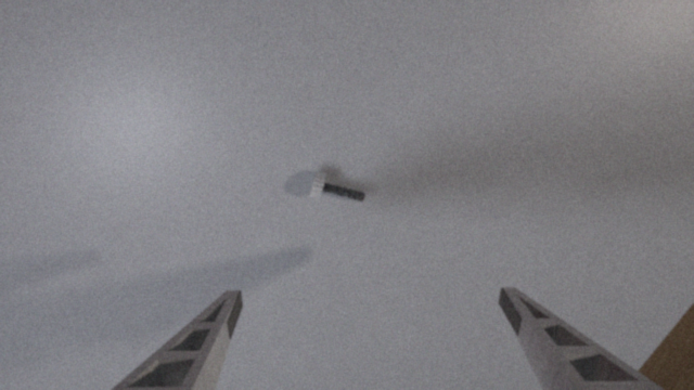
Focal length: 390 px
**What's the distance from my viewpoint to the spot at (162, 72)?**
19.2 centimeters.

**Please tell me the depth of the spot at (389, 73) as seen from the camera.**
19.4 centimeters.

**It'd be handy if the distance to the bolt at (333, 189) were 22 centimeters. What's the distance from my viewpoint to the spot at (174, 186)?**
21.6 centimeters.

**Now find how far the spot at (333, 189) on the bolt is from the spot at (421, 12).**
9.6 centimeters.

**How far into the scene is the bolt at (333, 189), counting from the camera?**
20.8 centimeters.

